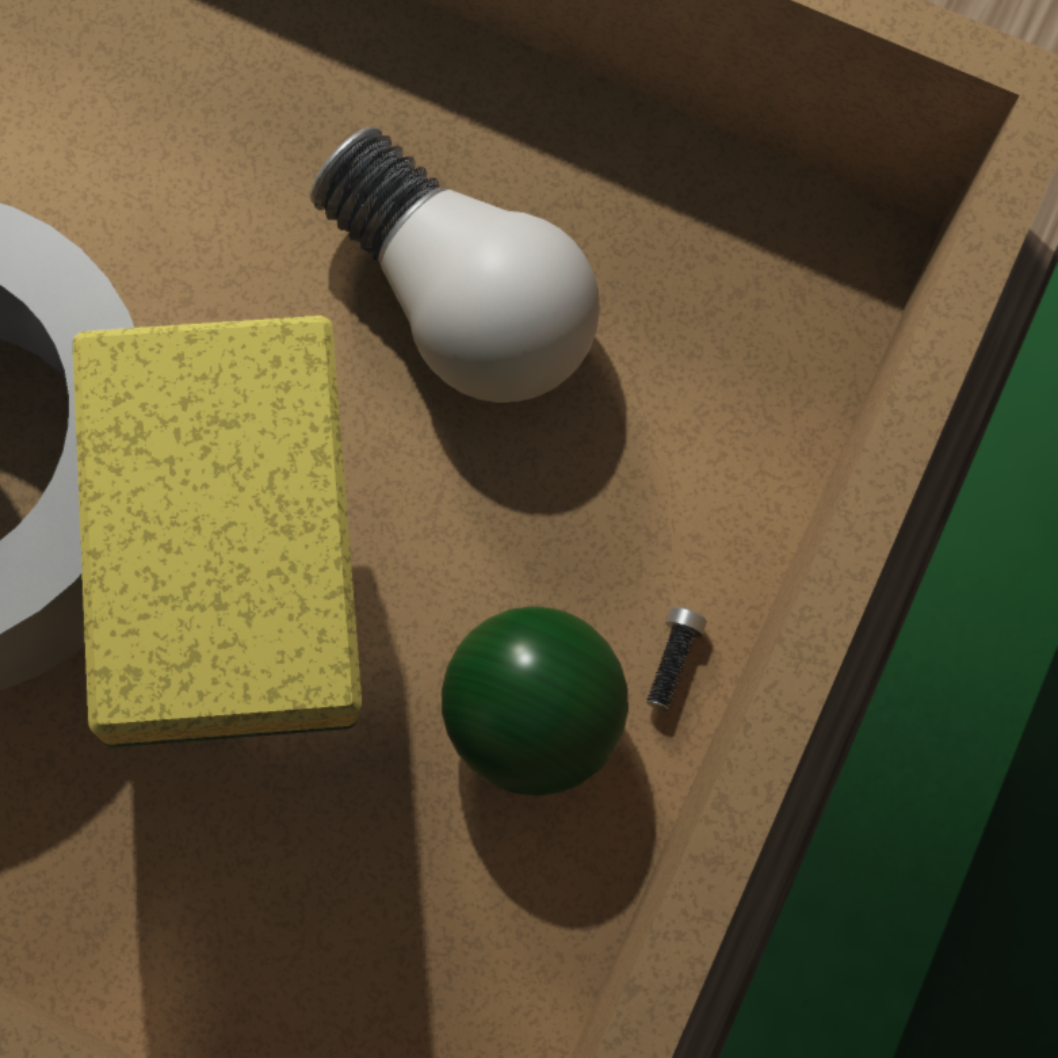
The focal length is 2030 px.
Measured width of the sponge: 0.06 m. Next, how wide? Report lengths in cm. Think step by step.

True size = 6.0 cm (from the question)
No estimate is needed, so the answer is 6.0 cm.
